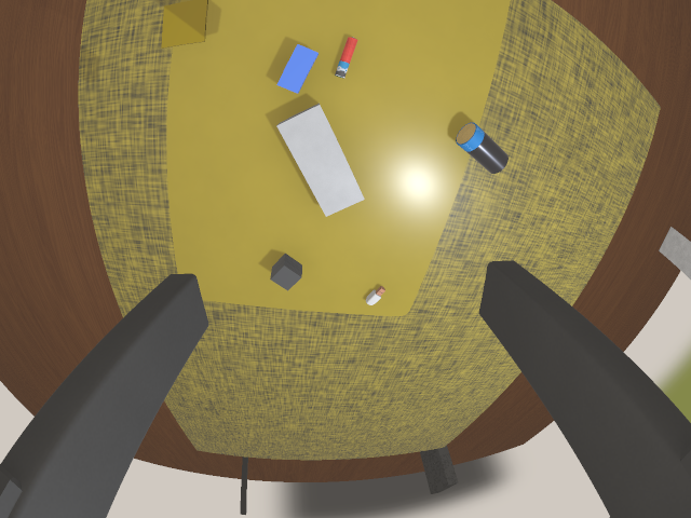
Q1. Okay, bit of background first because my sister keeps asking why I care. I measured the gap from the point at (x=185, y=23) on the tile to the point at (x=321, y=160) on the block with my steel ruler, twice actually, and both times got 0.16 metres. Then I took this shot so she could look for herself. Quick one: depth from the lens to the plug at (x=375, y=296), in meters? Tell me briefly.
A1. It's 0.304 metres away.

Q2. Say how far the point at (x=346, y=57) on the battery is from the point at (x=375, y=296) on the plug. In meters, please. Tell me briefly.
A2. I get 0.227 metres.

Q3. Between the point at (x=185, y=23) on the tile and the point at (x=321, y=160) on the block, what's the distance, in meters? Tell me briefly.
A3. From what you told me, 0.16 metres.

